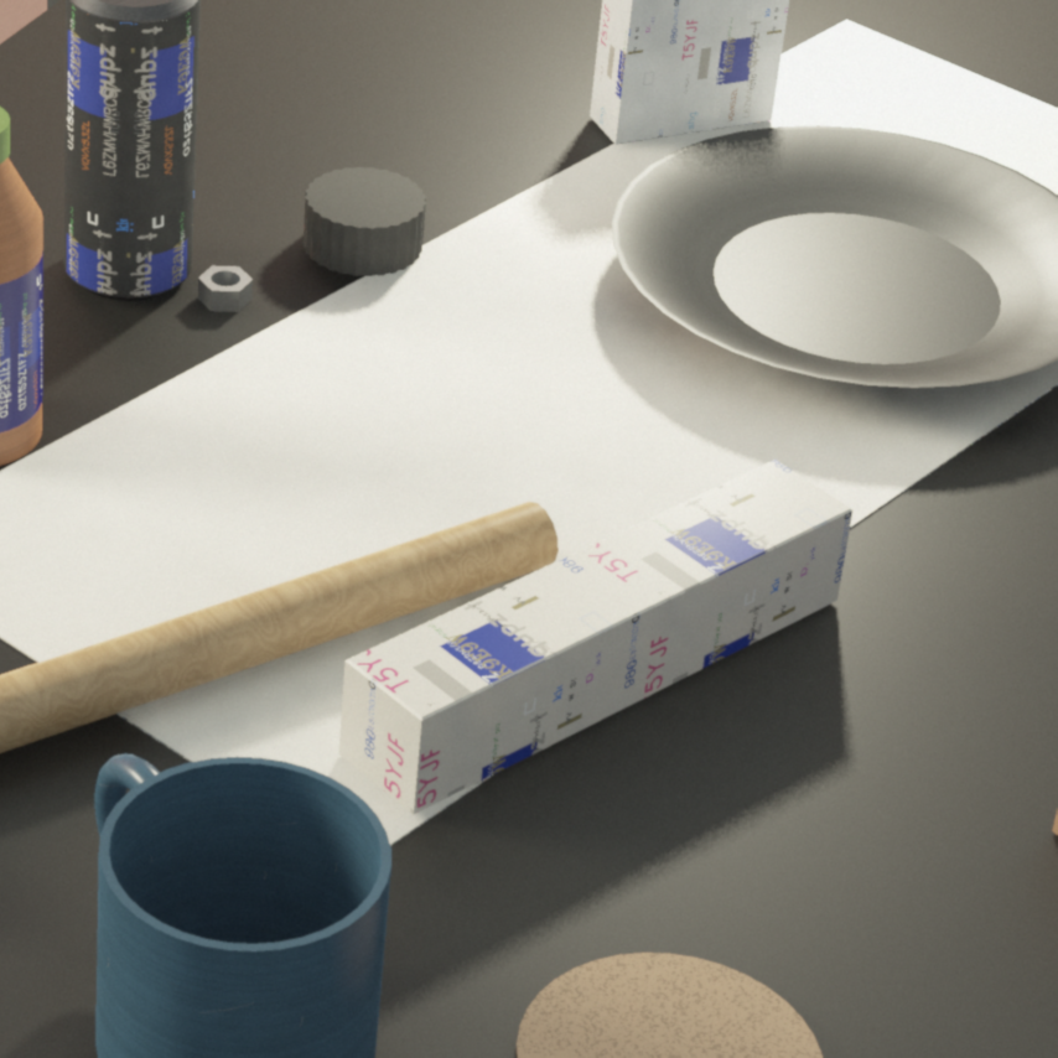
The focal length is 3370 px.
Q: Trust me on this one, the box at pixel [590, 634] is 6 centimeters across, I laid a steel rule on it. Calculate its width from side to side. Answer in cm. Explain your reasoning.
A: True size ≈ 6.0 cm (from the question)
Answer: 6.0 cm
